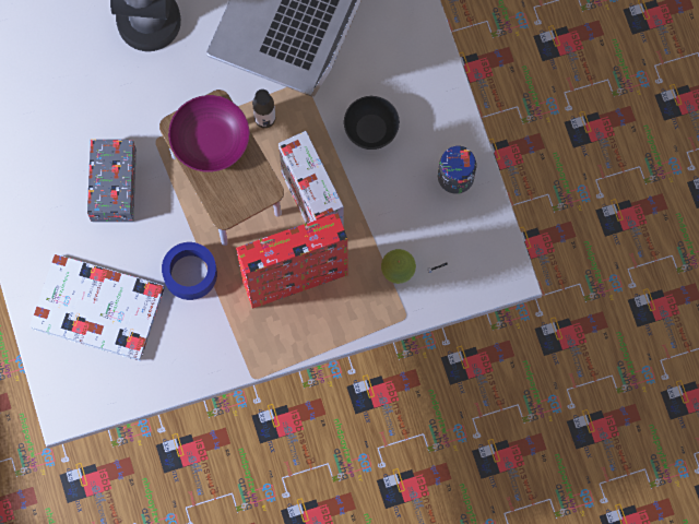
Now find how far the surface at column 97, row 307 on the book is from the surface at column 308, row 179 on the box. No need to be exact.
Between the surface at column 308, row 179 on the box and the surface at column 97, row 307 on the book, the distance is 0.5 meters.
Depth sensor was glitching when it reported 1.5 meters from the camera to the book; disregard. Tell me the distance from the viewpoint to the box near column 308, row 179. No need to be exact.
The range from the camera to the box near column 308, row 179 is 4.1 meters.
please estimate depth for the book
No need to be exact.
The camera is separated from the book by 4.2 meters.
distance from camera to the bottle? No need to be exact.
The distance between the lens and the bottle is 4.3 meters.
